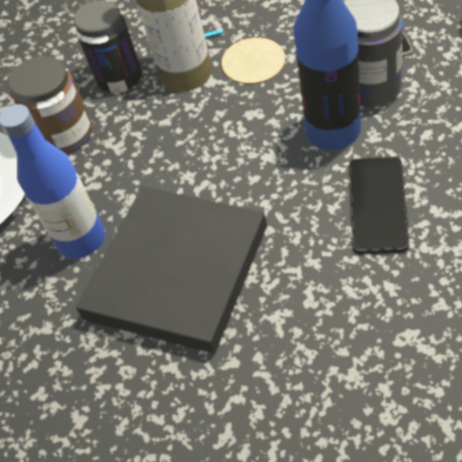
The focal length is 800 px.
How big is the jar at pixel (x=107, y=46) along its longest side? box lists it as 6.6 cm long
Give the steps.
Physical size ≈ 6.6 cm (given)
There's nothing to calculate: the length is 6.6 cm.
